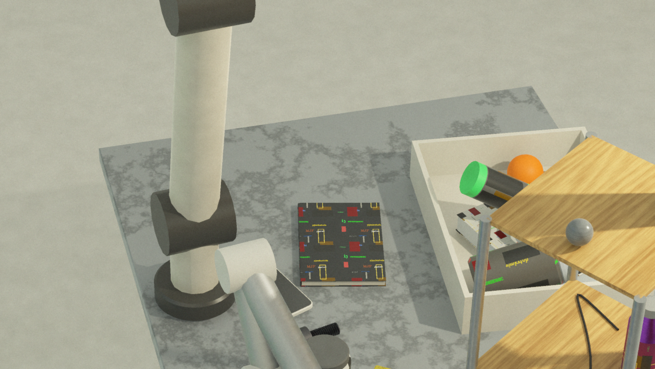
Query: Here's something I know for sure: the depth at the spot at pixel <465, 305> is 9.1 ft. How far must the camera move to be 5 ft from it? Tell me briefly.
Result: It works out to 4.1 ft.
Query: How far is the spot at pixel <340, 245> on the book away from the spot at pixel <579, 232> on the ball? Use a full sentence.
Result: The straight-line distance between the spot at pixel <340, 245> on the book and the spot at pixel <579, 232> on the ball is 2.7 ft.
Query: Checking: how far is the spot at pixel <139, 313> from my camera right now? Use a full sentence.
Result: Seen from the camera, the spot at pixel <139, 313> lies at a depth of 13.1 ft.
